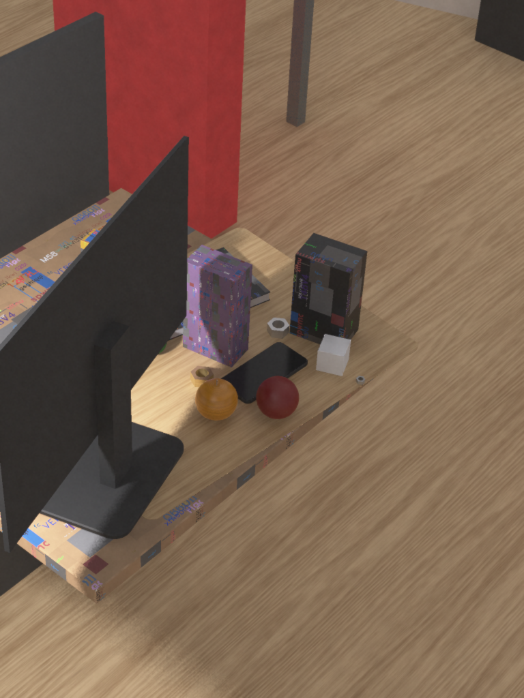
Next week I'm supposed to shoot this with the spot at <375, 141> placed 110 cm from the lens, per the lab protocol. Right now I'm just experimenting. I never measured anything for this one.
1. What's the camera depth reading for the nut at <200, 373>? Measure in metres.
~2.31 metres.
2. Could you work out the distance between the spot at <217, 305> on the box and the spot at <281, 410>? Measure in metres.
~0.2 metres.
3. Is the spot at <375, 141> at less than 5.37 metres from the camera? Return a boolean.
True
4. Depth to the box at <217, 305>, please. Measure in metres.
~2.26 metres.
